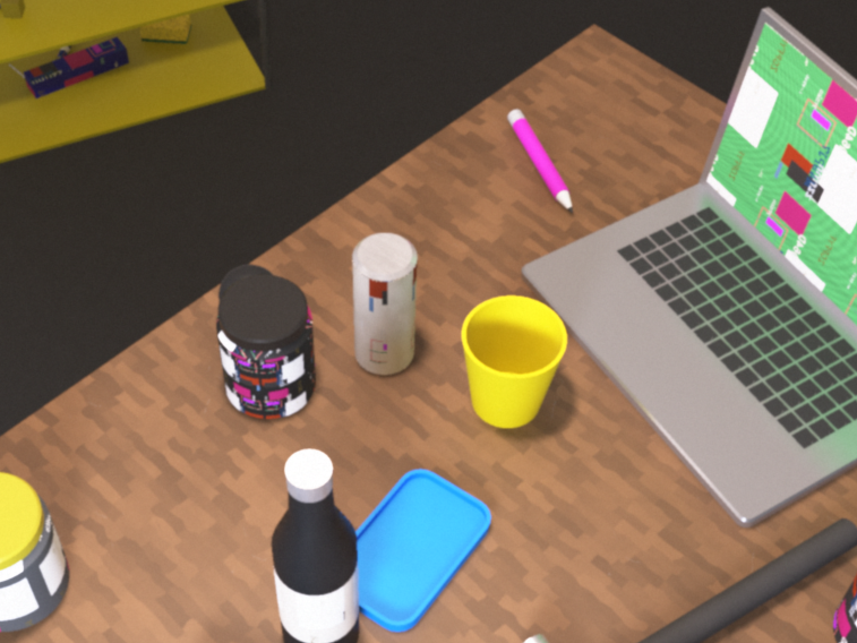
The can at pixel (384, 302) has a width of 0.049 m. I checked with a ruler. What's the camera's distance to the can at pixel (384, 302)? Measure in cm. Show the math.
Real size = 4.9 cm (given)
Edges: (353, 303), (414, 303)
Size in pixels = 414 - 353 = 61 px
Focal length ≈ 1360 px
Distance = focal length × real size / size in pixels = 1360 × 4.9 / 61 = 109.2 cm
